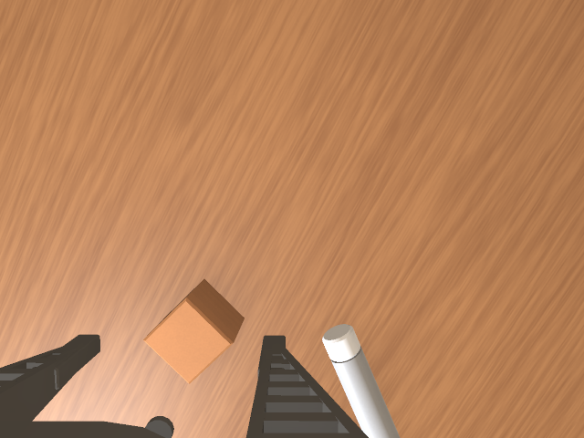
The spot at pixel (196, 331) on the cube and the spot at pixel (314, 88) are 107 millimetres apart.
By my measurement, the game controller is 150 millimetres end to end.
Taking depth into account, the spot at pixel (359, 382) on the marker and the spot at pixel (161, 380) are 91 millimetres apart.
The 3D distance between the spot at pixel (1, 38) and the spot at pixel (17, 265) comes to 98 millimetres.
